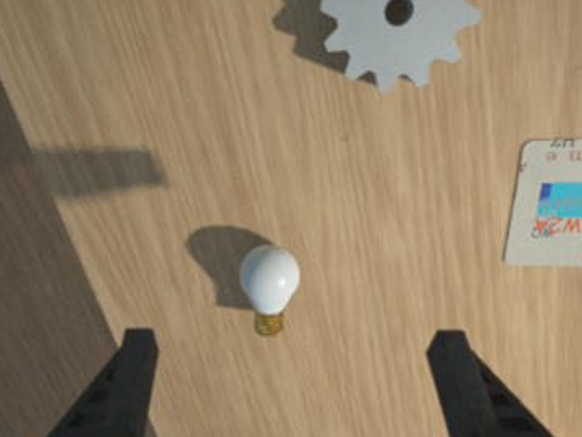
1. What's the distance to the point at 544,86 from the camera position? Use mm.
185 mm.
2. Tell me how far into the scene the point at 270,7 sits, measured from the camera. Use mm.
183 mm.
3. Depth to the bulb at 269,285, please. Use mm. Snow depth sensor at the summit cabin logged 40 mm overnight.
198 mm.
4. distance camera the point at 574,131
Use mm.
189 mm.
